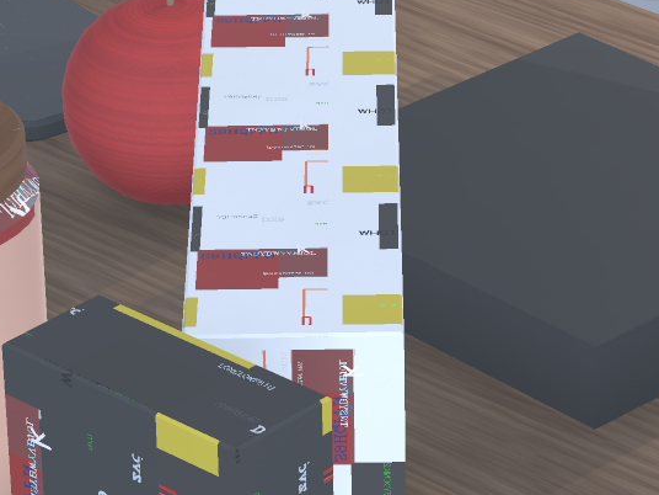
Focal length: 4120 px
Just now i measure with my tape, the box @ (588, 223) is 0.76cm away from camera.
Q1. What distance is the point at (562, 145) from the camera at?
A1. Approximately 144cm.

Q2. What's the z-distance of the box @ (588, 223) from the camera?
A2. 0.76cm can't be right. It looks like about 139cm.

